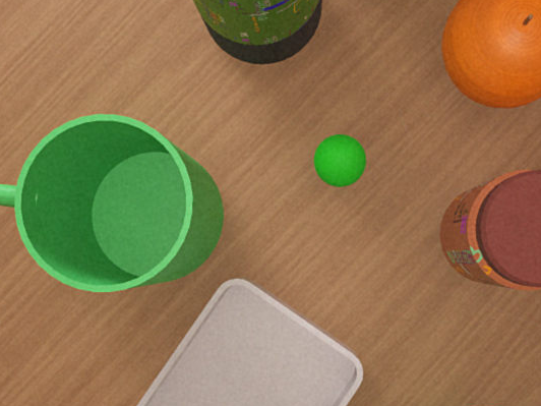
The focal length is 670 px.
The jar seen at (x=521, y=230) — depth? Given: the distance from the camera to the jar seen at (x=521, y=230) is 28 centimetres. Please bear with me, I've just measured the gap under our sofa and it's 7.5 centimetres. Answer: 28 centimetres
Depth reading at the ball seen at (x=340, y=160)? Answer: approx. 35.2 centimetres
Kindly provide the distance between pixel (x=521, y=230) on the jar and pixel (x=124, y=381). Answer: approx. 23.1 centimetres
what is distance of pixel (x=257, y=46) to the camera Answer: approx. 35.5 centimetres
